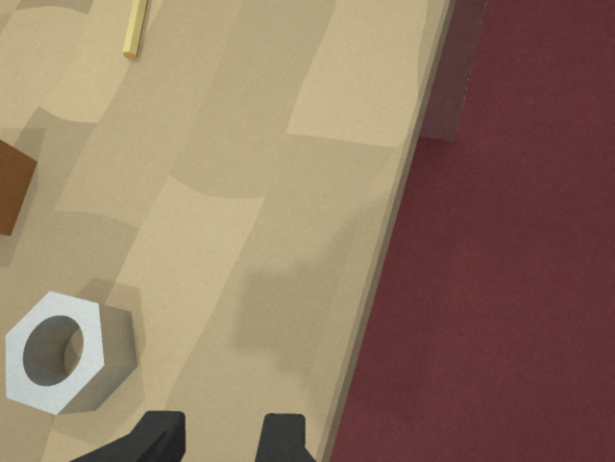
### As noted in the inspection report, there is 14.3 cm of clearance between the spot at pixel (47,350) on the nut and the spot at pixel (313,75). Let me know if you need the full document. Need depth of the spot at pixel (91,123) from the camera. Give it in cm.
19 cm.

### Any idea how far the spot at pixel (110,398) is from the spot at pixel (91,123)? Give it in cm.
11.8 cm.

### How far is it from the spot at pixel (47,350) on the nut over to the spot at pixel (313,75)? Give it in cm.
14.3 cm.

